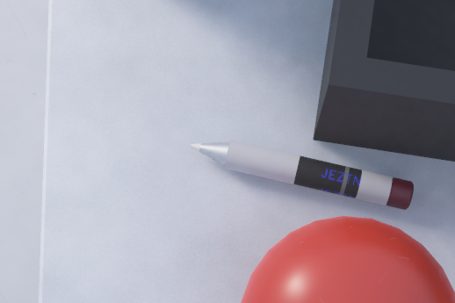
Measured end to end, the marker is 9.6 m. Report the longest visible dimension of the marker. I think there's been a mix-up: it looks like 9.6 cm, not 9.6 m.
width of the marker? ~1.1 cm
